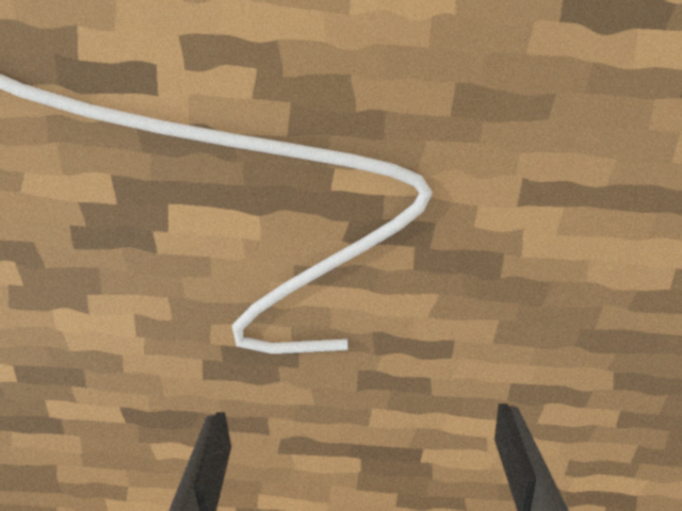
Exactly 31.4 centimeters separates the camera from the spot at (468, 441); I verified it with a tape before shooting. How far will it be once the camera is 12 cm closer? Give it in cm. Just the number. 19.4
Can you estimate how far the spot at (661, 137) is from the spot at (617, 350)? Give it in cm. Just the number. 11.4
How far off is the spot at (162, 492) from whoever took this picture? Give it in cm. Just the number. 34.2
